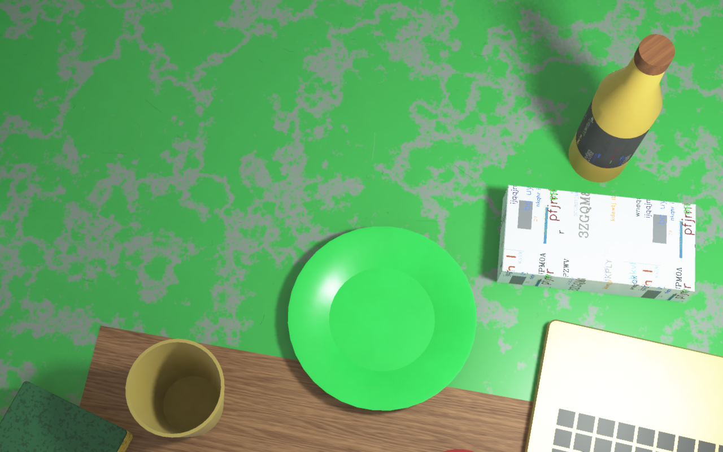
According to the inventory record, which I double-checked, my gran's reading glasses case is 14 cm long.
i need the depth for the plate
103.5 cm
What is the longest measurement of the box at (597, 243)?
18.8 cm
